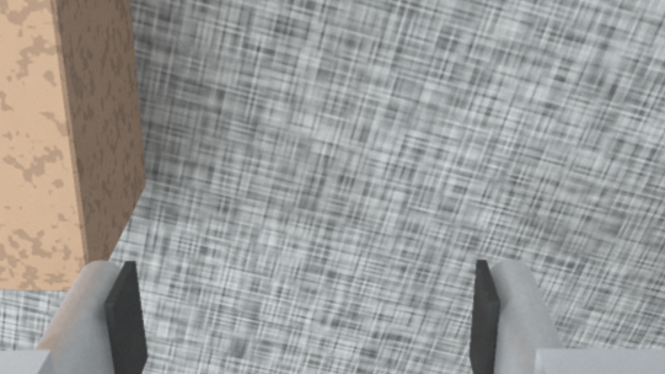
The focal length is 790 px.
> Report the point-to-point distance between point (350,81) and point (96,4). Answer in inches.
It's about 2.8 inches.
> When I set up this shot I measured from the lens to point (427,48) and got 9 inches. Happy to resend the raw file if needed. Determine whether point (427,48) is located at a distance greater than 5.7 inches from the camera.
yes
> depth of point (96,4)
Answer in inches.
It's 7.5 inches away.
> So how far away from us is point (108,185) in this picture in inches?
That's 8.1 inches.
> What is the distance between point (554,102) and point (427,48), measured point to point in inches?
It comes to 1.7 inches.
